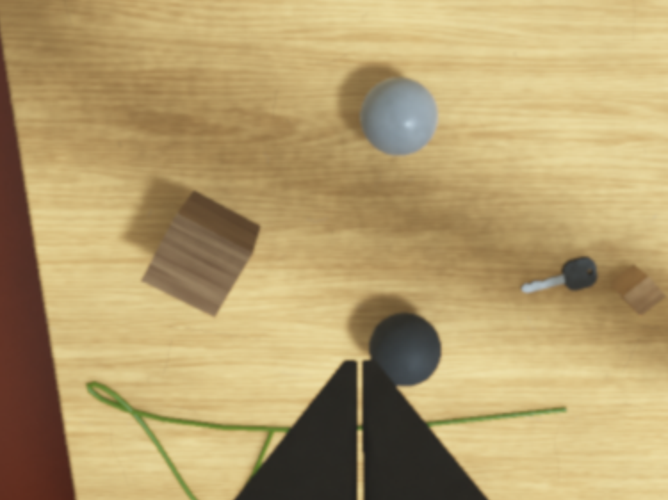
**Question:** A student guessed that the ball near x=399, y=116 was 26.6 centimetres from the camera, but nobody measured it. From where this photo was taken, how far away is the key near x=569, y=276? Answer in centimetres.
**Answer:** 36.3 centimetres

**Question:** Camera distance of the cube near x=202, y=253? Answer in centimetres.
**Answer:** 31.3 centimetres

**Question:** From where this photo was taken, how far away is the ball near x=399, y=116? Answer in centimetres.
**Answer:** 29.1 centimetres

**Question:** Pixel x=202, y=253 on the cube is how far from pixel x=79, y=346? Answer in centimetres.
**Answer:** 12.3 centimetres

